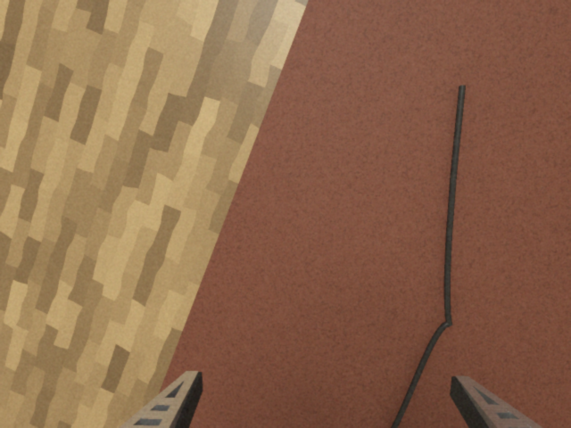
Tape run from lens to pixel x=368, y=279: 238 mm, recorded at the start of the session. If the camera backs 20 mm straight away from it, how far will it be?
258 mm
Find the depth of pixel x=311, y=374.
around 253 mm
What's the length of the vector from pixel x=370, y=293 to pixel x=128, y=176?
around 191 mm
